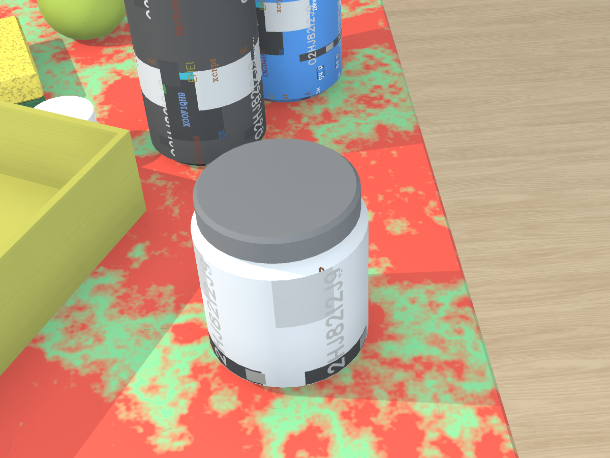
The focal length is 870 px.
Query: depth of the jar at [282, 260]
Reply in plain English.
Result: Close to 369 mm.
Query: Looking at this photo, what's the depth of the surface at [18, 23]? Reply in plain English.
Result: Approximately 670 mm.
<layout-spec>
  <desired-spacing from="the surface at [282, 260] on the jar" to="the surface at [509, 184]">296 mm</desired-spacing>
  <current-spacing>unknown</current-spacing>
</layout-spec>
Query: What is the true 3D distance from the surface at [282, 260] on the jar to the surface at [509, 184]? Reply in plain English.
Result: 1348 mm or so.
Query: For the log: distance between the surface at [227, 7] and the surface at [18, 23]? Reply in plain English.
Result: Around 249 mm.
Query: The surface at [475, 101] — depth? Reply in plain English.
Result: 1877 mm or so.
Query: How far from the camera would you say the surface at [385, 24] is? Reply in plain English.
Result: Looks like 701 mm.
